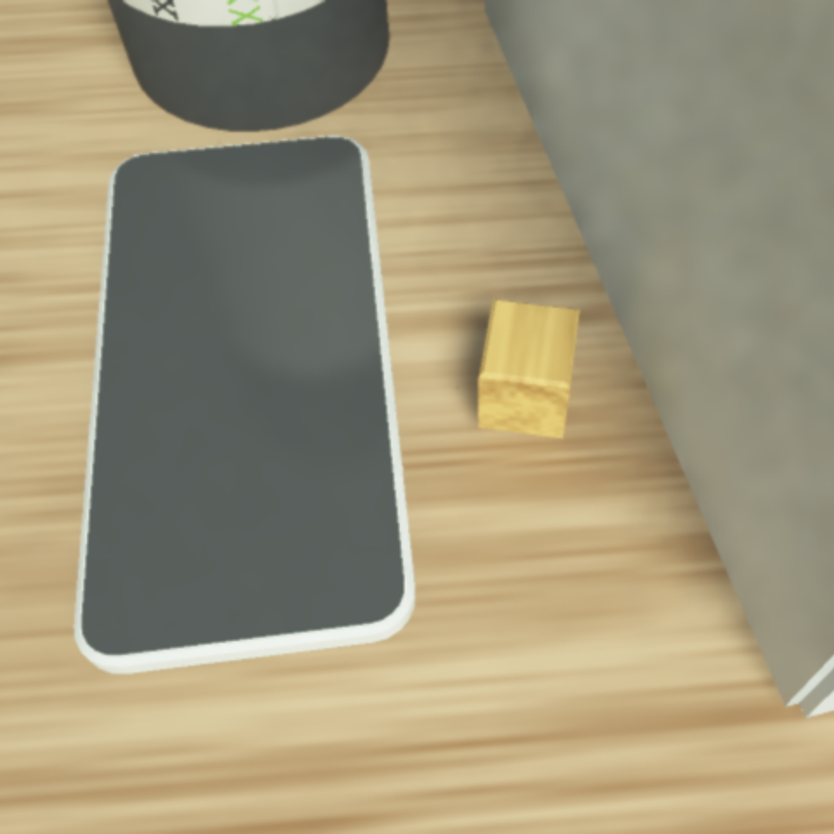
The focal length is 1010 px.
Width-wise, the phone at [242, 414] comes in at 77 millimetres.
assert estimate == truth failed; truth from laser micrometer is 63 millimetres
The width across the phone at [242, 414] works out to 63 millimetres.
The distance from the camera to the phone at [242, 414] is 211 millimetres.
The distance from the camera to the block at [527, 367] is 199 millimetres.
